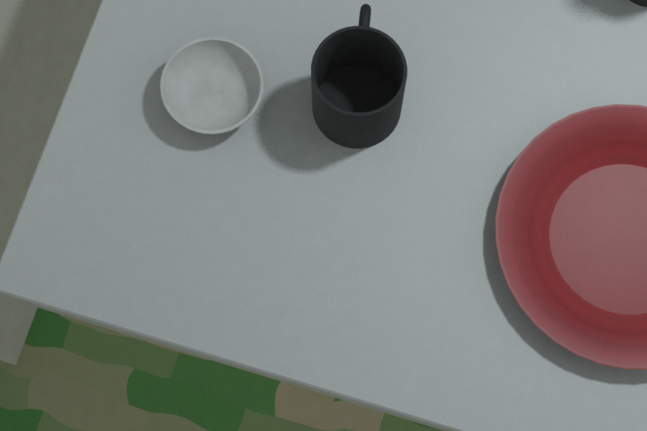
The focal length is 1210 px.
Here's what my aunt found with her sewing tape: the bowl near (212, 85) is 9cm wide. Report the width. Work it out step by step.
Actual span = 9.0 cm, as given
So the width is 9.0 cm.
